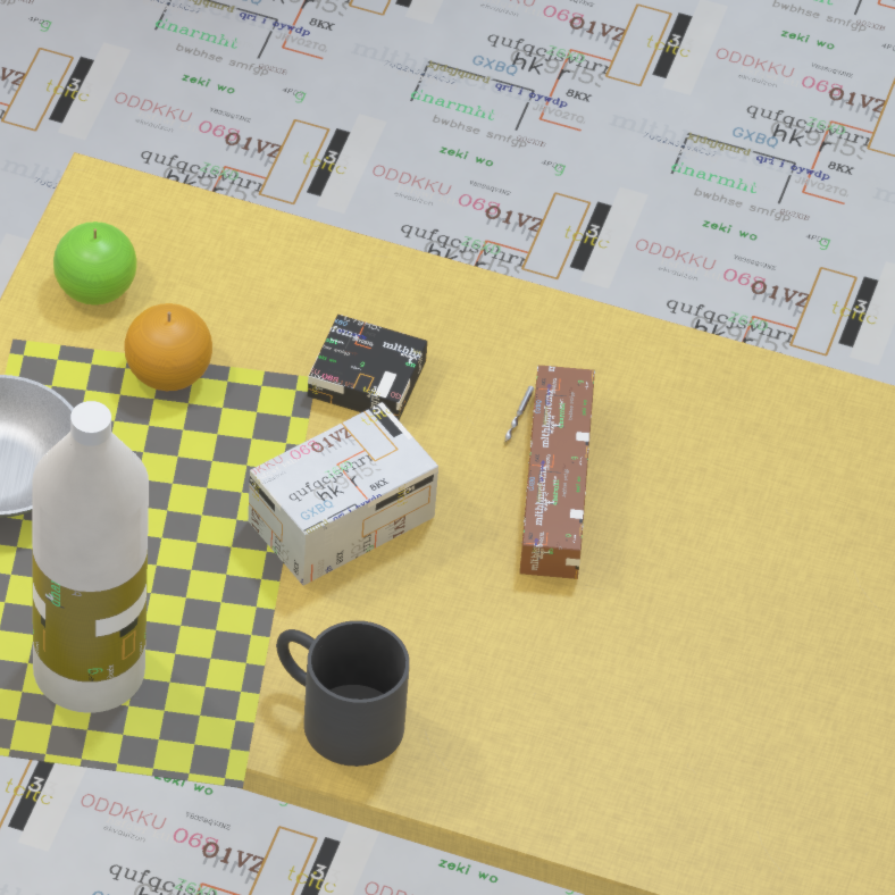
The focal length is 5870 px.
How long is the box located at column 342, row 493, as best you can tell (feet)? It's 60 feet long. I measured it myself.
Roughly 0.5 feet. The 60 feet figure must have the wrong number or unit.
